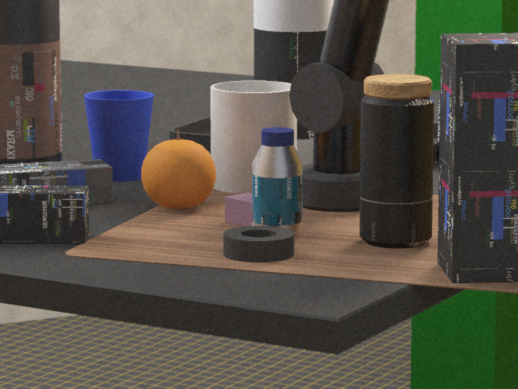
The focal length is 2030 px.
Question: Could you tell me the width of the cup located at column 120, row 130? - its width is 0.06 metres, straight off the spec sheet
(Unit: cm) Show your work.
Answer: Physical span = 6.0 cm (your figure)
Answer: 6.0 cm
